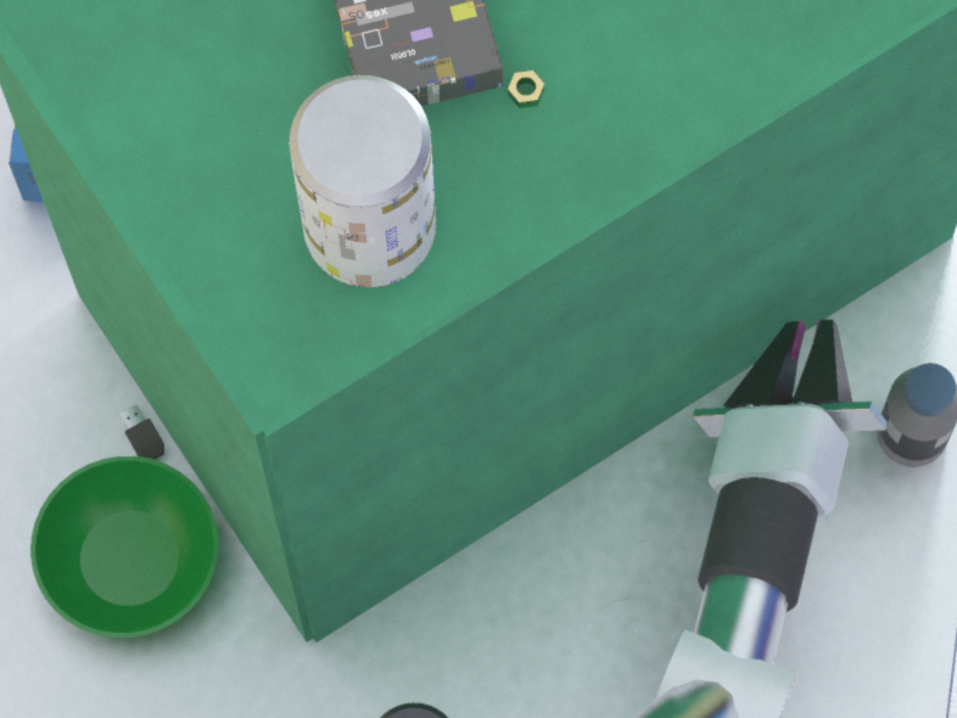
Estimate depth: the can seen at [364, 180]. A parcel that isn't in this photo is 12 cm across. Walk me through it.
True span ≈ 6.5 cm
Endpoints: (296, 185), (433, 177)
Span in the image = √((433 − 296)² + (185 − 177)²) = 137 px
Focal length ≈ 3340 px
Distance from the camera = focal length × true span ÷ span in the image = 3340 × 6.5 ÷ 137 = 158.5 cm
